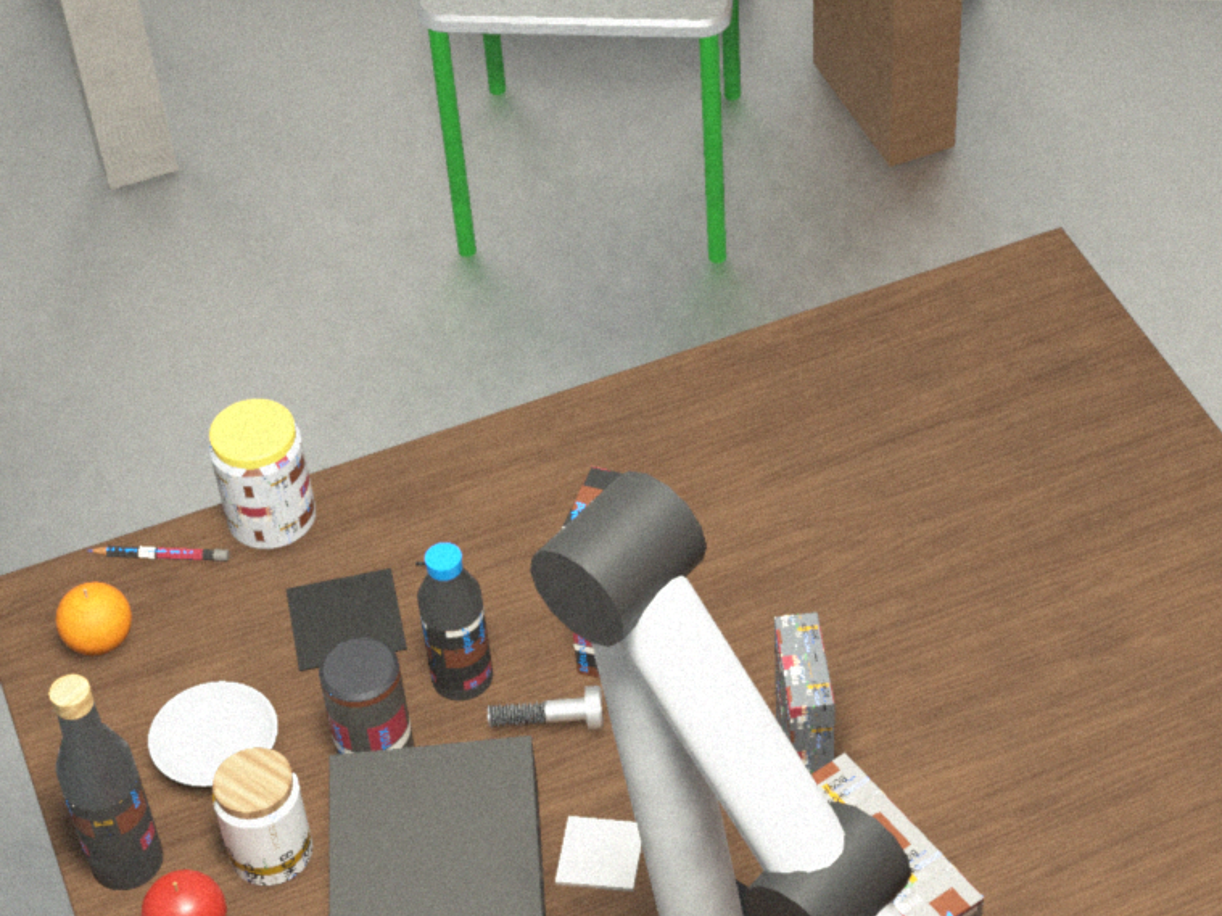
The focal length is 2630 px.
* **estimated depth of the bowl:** 2.27 m
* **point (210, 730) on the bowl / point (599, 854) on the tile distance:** 0.37 m
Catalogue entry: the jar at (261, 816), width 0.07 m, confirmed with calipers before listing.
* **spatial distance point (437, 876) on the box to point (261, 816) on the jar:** 0.16 m
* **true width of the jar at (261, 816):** 0.07 m
